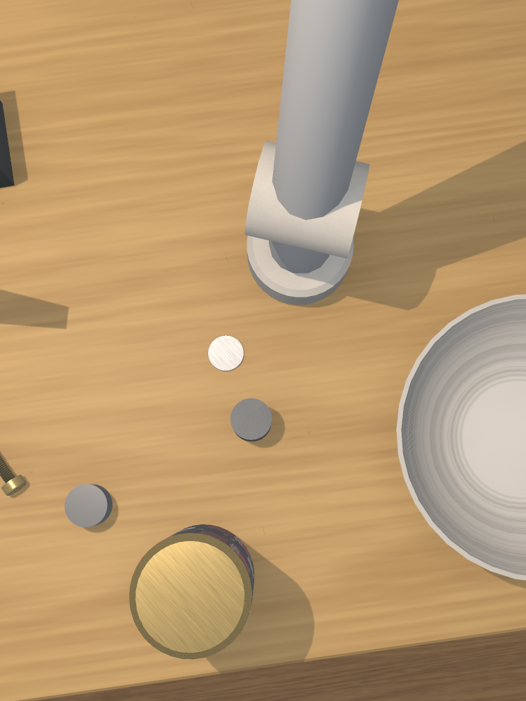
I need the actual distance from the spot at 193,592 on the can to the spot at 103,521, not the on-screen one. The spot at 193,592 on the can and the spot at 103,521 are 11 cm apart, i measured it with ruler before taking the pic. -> 11 cm
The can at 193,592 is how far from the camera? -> 40.2 cm
